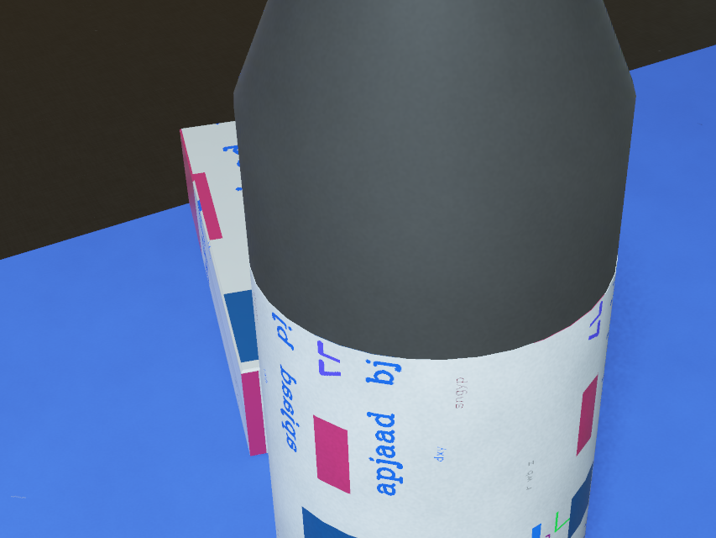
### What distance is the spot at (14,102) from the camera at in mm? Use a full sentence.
The spot at (14,102) has a depth from the camera of 2097 mm.

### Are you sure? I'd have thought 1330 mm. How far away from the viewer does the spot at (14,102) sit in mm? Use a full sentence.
Relative to the camera, the spot at (14,102) sits at a depth of 2097 mm.

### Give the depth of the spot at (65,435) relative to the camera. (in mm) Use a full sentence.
The camera is separated from the spot at (65,435) by 425 mm.

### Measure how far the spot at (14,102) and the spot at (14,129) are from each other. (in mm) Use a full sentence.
A straight line from the spot at (14,102) to the spot at (14,129) would be 102 mm long.

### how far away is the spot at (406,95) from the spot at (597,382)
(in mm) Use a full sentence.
The distance from the spot at (597,382) to the spot at (406,95) is 85 mm.

